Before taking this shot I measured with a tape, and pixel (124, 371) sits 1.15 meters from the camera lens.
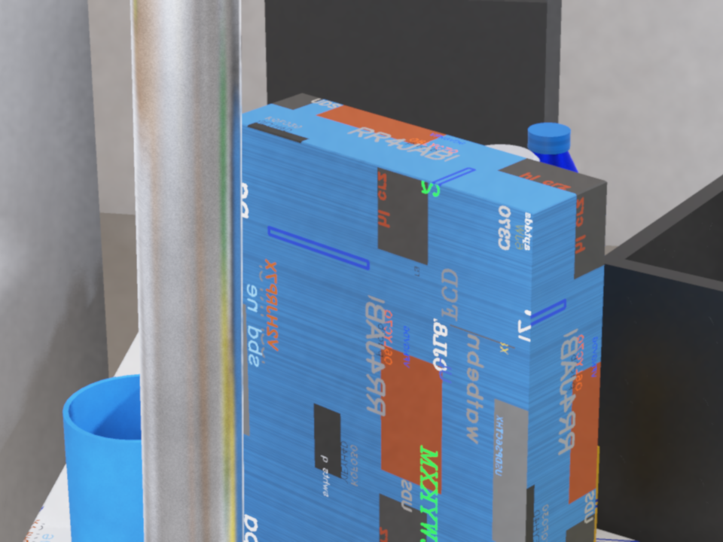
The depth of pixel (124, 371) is 1.15 meters.
